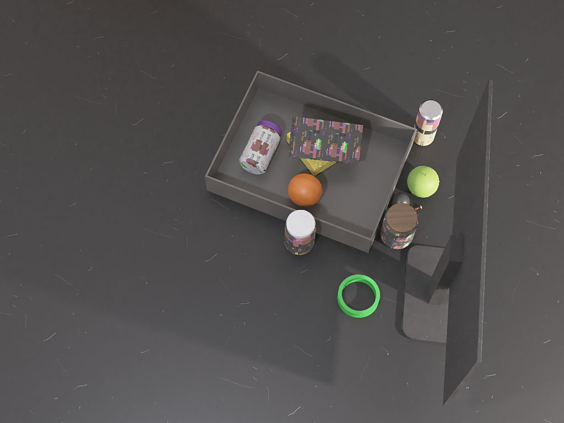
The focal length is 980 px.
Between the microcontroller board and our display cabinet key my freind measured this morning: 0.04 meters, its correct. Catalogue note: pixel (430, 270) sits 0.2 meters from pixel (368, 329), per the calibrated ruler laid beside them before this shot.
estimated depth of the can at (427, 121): 2.27 meters
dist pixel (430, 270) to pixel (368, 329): 0.2 meters
